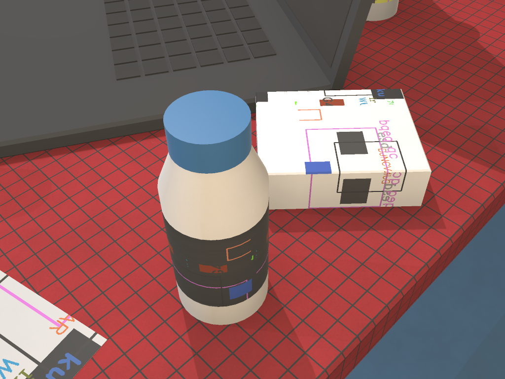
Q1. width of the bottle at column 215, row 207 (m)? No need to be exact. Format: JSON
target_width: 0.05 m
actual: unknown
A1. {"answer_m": 0.04}

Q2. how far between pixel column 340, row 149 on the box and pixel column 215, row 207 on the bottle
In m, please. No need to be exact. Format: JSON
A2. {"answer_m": 0.11}

